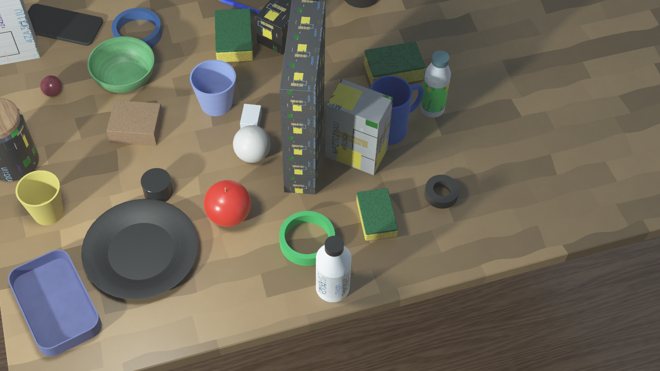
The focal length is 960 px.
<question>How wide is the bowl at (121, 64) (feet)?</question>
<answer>0.4 ft</answer>
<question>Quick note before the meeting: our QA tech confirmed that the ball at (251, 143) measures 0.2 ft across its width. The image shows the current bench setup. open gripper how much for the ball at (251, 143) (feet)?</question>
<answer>0.2 ft</answer>
